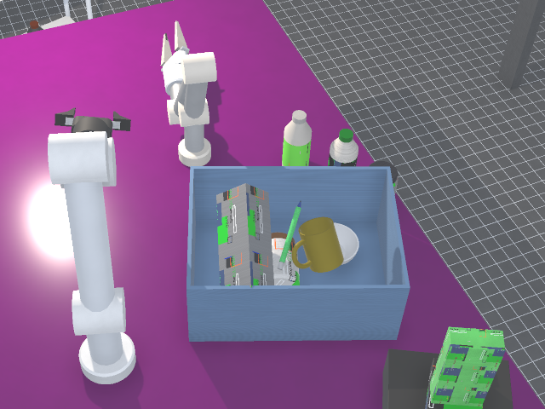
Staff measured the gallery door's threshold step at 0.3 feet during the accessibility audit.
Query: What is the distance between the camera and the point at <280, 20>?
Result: 11.4 feet
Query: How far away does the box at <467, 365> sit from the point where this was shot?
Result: 4.8 feet
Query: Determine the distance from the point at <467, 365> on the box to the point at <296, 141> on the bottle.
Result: 2.3 feet
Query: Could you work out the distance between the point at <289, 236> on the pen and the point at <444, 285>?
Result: 1.1 feet
